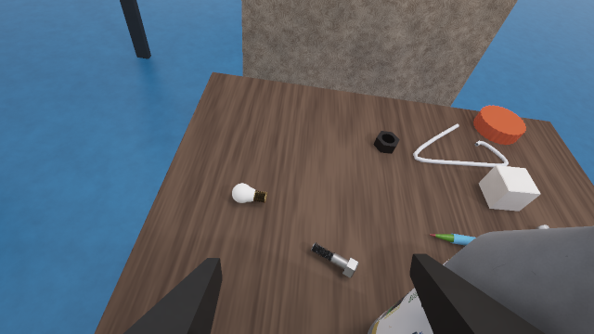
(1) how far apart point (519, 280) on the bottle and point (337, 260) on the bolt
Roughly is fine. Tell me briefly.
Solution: approx 17 centimetres
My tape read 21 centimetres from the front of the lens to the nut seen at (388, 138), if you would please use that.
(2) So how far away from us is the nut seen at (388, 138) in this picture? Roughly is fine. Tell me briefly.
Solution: 21 centimetres from the camera.
